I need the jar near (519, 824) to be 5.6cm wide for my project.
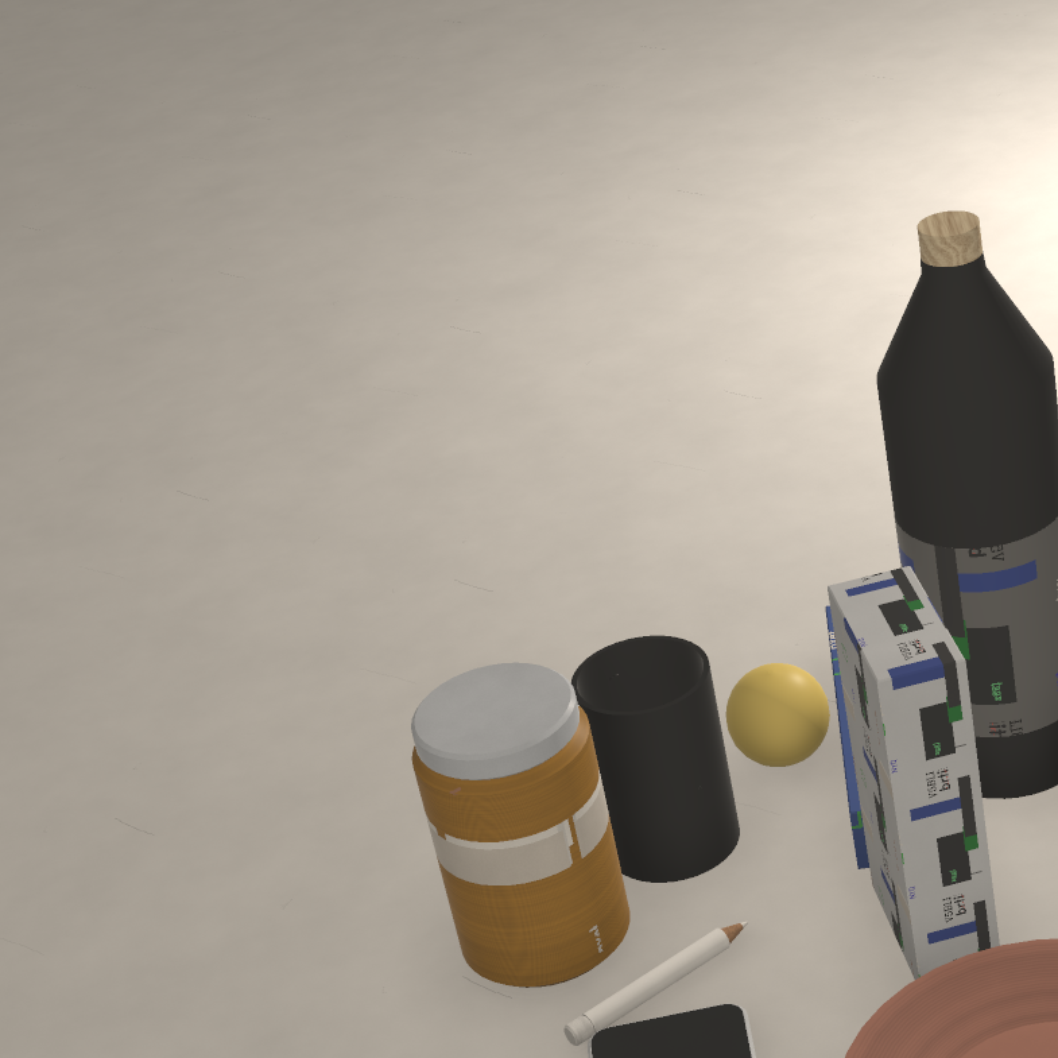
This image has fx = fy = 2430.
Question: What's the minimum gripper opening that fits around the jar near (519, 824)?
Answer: 8.5cm

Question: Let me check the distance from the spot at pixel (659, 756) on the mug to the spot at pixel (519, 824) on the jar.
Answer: 10.1cm

